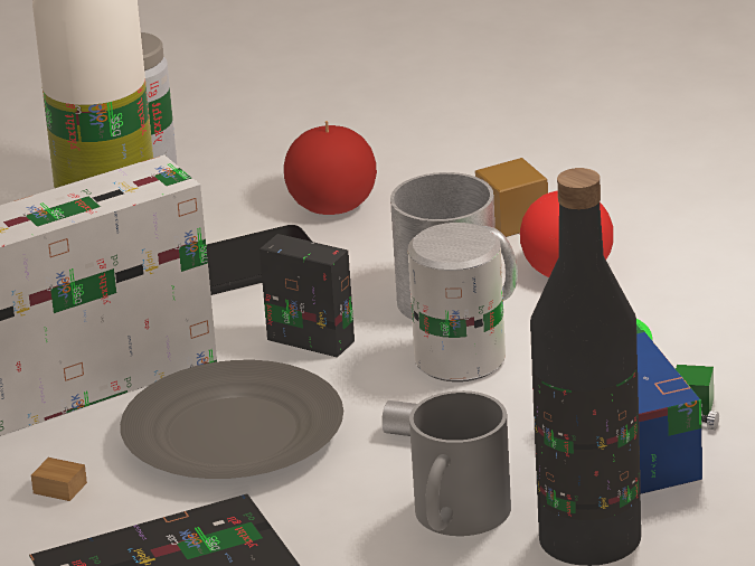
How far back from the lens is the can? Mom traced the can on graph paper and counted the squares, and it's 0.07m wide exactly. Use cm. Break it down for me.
Real span = 7.0 cm (given)
Endpoints: (410, 304), (503, 299)
Span in pixels = √((503 - 410)² + (304 - 299)²) = 93 px
Focal length ≈ 3270 px
Depth = focal length × real span / span in pixels = 3270 × 7.0 / 93 = 246.1 cm
